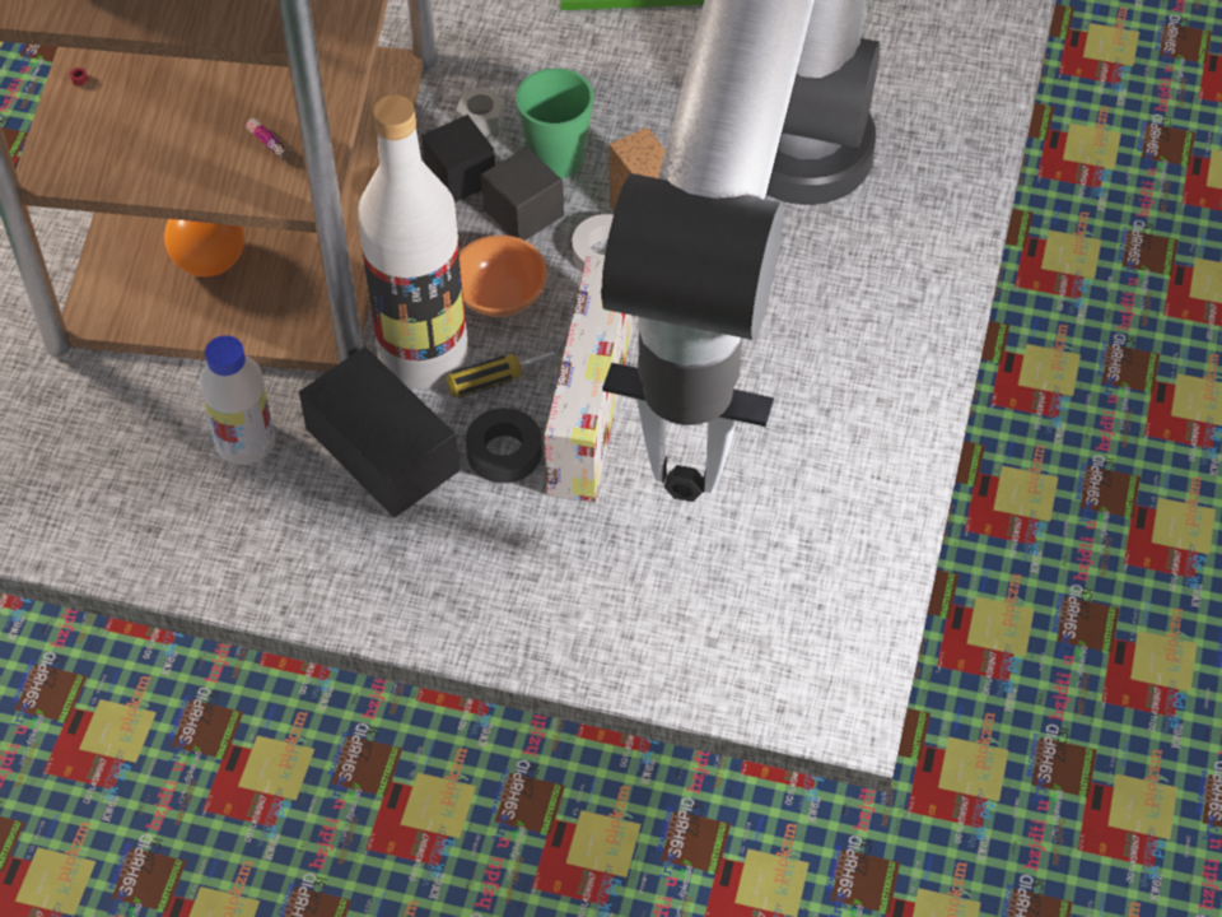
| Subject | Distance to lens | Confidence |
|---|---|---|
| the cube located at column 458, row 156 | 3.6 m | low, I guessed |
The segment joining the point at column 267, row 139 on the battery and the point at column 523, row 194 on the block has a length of 0.26 m.
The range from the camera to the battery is 1.89 m.
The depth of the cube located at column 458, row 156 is 2.09 m.
